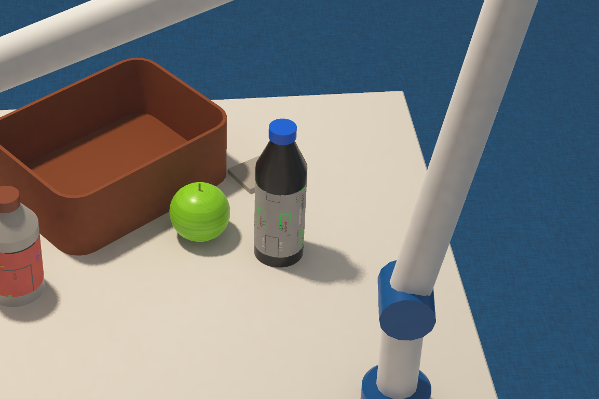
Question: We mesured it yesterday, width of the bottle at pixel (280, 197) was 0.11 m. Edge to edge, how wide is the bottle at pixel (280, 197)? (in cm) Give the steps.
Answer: Actual span = 11.0 cm (your figure)
No estimate is needed, so the answer is 11.0 cm.
